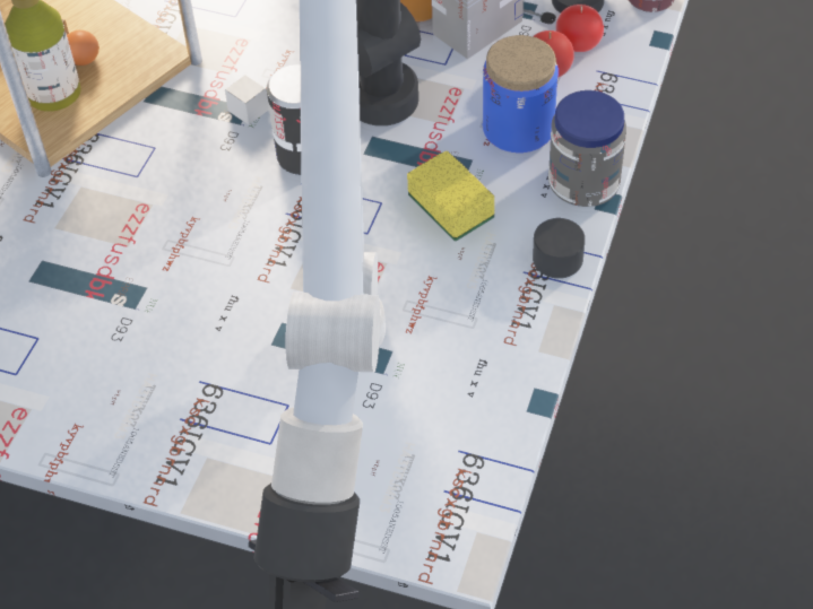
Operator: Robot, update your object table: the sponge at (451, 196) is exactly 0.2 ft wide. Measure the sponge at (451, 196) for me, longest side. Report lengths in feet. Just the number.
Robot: 0.3
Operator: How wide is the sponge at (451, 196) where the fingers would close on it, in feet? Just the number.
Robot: 0.2
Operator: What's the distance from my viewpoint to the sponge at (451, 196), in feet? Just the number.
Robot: 5
